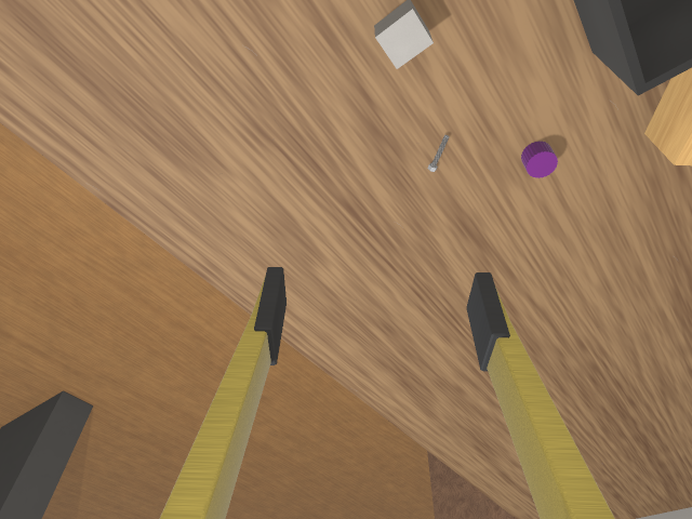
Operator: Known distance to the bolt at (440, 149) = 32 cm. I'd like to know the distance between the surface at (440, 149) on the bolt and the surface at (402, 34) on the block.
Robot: 8.6 cm
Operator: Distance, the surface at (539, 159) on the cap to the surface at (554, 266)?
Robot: 11.6 cm
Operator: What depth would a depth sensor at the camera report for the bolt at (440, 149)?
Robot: The camera is 32 cm from the bolt at (440, 149).
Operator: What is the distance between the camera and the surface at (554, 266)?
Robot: That's 39.3 cm.
